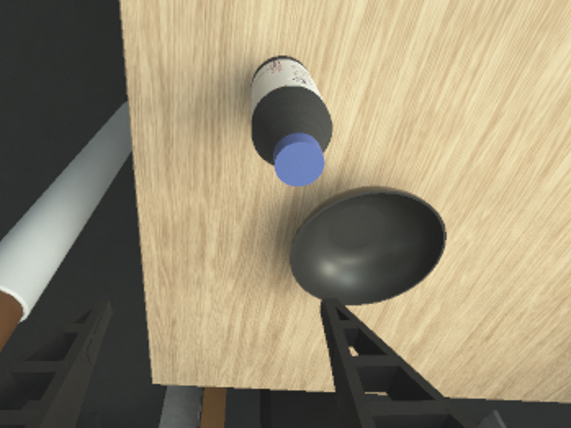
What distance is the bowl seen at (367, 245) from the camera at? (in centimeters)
45.9 cm
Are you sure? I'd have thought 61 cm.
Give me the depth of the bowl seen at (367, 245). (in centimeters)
45.9 cm
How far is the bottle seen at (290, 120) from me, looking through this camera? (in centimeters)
21.8 cm
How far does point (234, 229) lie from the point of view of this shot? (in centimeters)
43.1 cm
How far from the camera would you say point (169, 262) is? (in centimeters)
45.5 cm
